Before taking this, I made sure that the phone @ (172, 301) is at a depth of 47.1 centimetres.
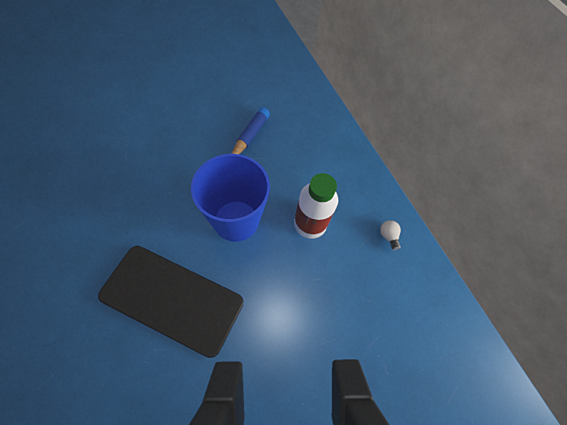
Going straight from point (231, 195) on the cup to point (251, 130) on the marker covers 13.4 centimetres.
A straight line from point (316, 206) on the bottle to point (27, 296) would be 42.5 centimetres long.
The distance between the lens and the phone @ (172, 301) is 47.1 centimetres.
